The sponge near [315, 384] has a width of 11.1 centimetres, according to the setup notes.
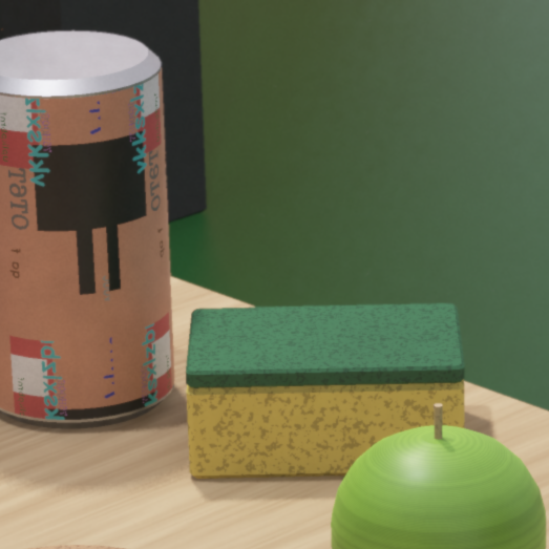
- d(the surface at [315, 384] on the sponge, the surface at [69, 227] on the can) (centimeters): 12.3
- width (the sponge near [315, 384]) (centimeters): 11.1
